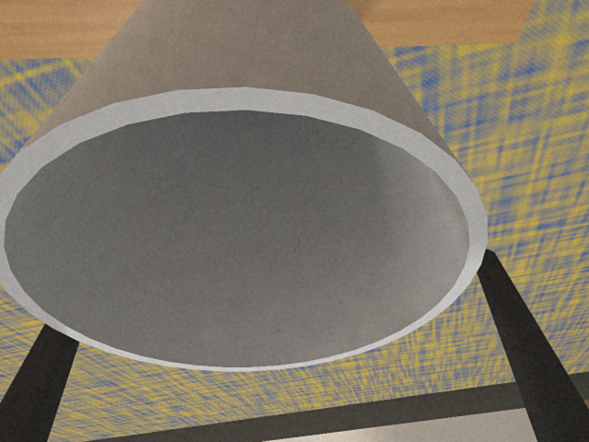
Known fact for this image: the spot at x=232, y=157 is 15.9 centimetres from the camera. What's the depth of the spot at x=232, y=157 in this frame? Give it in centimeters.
15.9cm.
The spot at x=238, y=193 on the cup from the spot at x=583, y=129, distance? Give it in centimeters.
Around 17.4cm.
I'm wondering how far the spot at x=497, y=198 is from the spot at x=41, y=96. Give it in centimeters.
Around 23.6cm.
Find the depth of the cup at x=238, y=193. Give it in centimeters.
Around 15.1cm.
